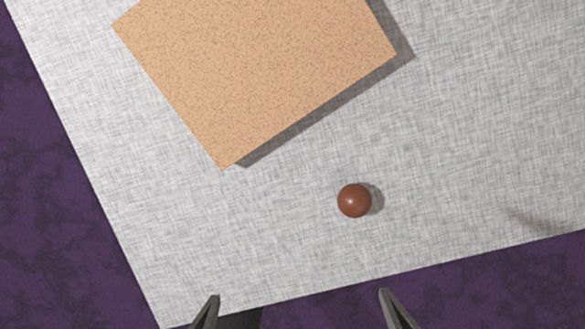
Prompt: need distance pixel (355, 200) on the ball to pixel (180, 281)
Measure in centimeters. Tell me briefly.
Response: 25.4 centimetres

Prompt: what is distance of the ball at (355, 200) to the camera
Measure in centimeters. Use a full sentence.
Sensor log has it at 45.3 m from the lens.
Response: It looks closer to 45.3 centimetres, so I'd double-check that 45.3 m.

